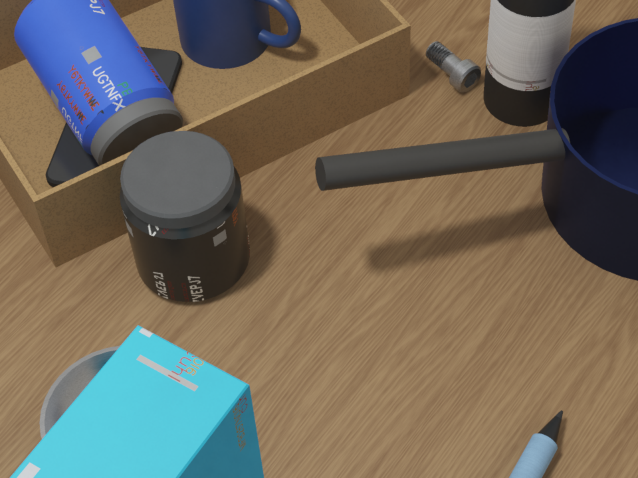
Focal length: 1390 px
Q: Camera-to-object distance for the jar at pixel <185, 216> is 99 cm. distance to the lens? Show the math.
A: Distance ~ 99.0 cm (your figure)
There's nothing to calculate: the depth is 99.0 cm.
